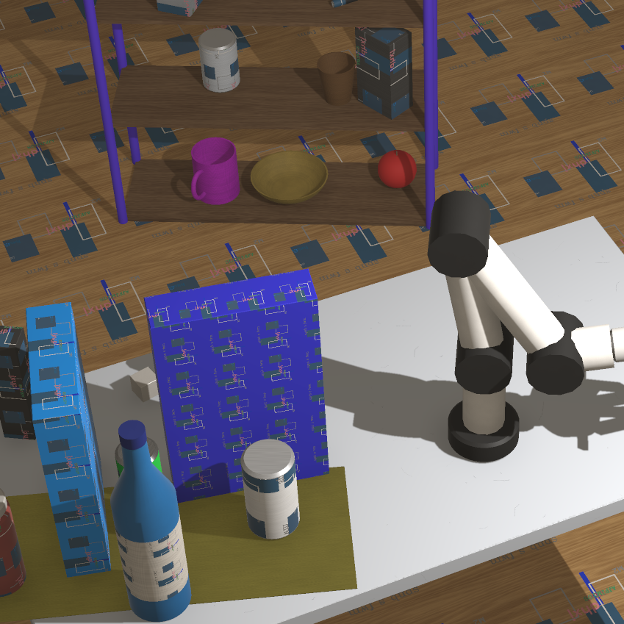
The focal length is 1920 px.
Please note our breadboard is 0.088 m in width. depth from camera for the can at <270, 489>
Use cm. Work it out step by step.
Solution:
Real size ≈ 6.4 cm
Edges: (244, 491), (296, 486)
Size in the image = √((296 - 244)² + (491 - 486)²) = 52 px
Distance from the camera = focal length × real size / size in the image = 1920 × 6.4 / 52 = 236.3 cm
